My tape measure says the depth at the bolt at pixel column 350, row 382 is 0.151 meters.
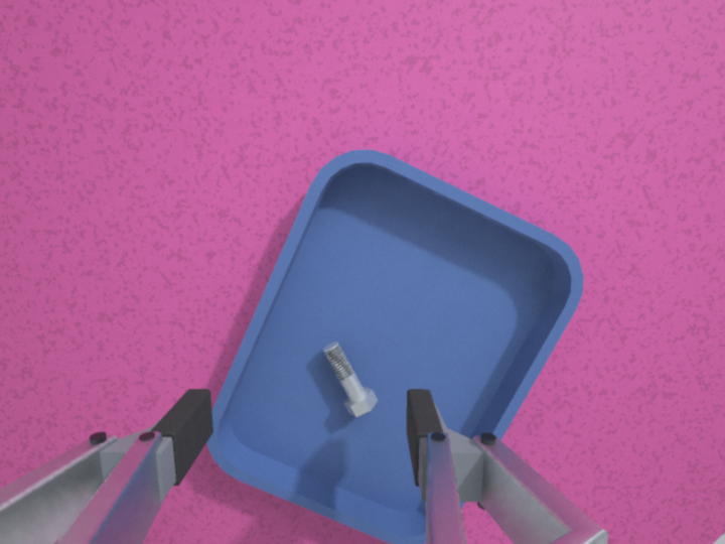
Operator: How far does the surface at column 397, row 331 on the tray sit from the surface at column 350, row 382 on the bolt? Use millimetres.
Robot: 25
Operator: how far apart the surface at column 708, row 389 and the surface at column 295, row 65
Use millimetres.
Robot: 192
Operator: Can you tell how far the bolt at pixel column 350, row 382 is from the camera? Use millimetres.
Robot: 151
